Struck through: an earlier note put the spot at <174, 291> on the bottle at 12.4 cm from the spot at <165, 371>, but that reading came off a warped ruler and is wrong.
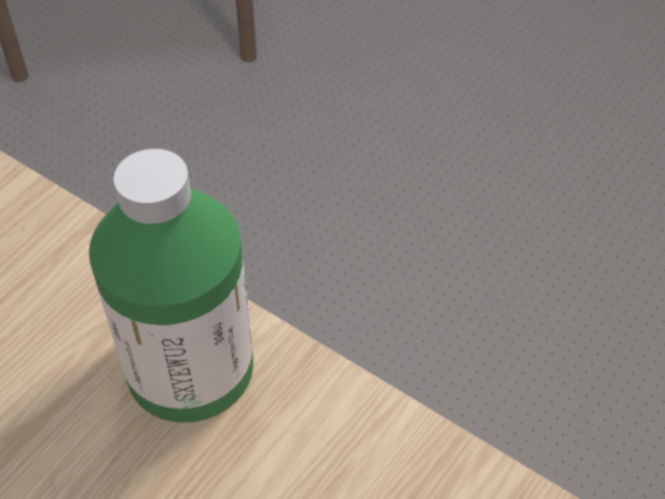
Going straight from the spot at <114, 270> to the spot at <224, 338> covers 6.6 cm.
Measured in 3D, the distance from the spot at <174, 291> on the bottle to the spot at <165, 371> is 5.9 cm.
